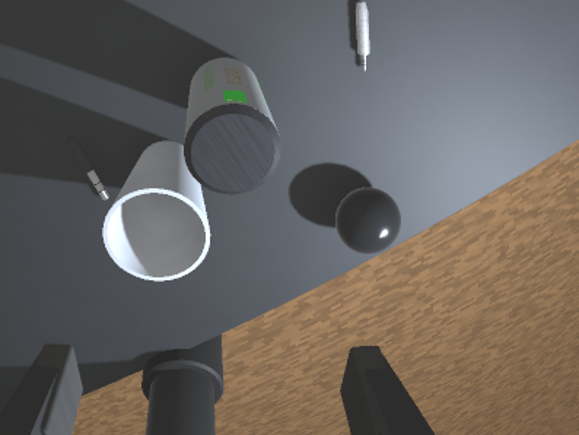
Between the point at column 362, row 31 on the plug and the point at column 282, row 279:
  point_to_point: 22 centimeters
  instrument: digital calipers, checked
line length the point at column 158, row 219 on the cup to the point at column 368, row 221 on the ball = 15 centimeters.
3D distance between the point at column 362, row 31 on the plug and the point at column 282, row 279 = 22 centimeters.
